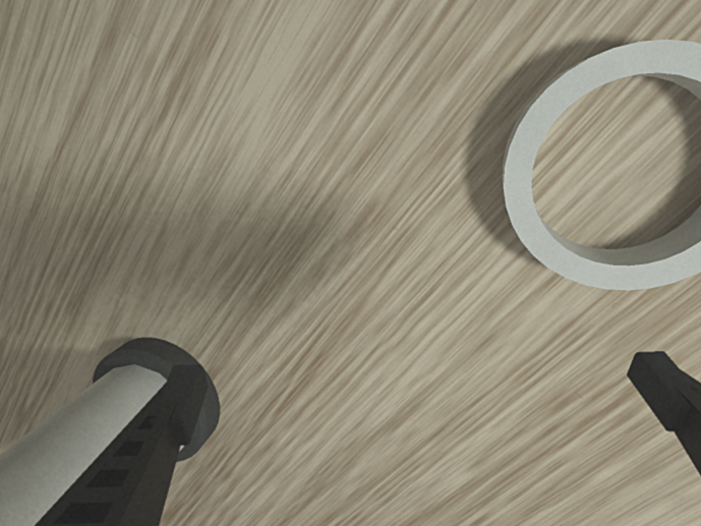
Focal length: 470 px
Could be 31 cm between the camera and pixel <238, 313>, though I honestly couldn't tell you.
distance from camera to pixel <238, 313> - 29.1 cm
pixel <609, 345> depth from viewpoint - 23.7 cm
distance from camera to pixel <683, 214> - 21 cm
